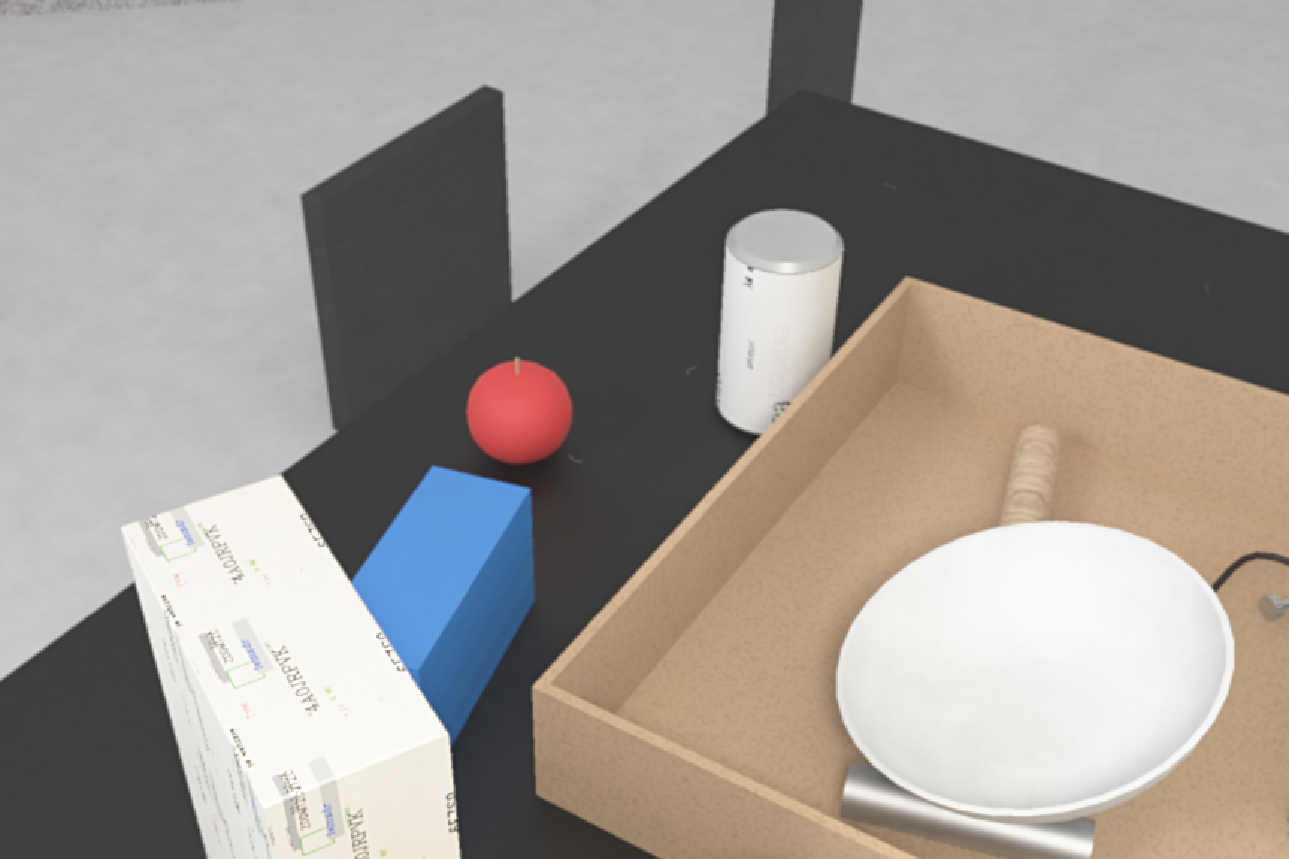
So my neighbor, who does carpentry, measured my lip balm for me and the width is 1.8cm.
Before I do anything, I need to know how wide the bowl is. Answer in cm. It's about 17cm across.
